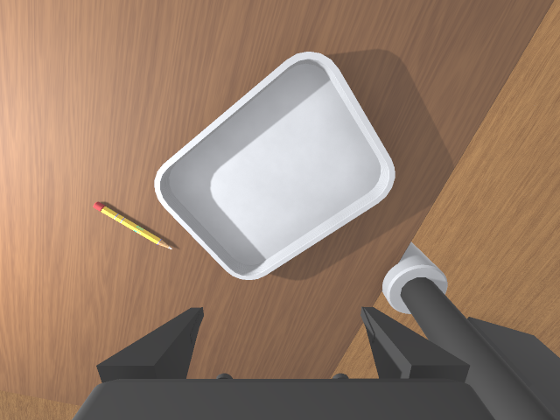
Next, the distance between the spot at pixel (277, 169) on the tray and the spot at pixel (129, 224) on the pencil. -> 21.5cm
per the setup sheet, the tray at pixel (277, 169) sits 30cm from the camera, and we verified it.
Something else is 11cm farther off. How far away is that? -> 41cm
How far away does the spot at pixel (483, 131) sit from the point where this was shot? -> 92.1cm
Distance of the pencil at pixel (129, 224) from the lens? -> 31.8cm
